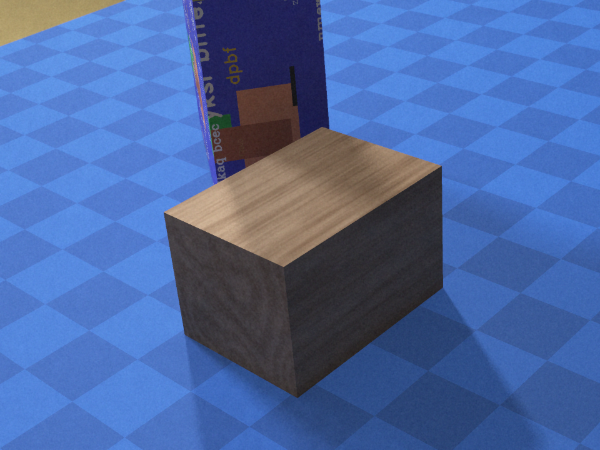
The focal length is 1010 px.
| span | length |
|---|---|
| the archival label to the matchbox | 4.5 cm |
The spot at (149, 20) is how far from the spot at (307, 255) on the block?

31.5 cm

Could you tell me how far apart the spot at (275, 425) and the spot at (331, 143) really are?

8.7 cm

